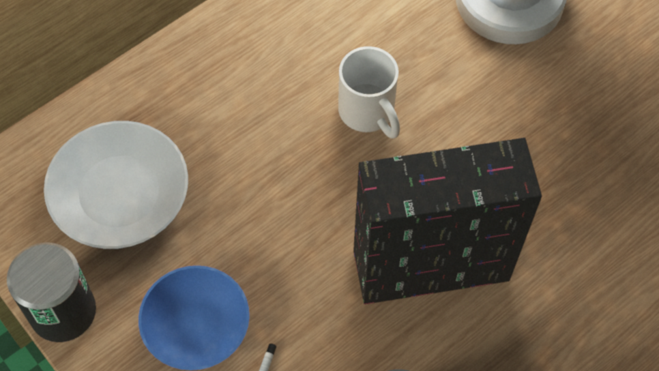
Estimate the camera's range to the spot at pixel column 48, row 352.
about 1.265 m

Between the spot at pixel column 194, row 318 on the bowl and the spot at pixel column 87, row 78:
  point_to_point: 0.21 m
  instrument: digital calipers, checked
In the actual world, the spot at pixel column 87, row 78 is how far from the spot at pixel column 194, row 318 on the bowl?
0.21 m

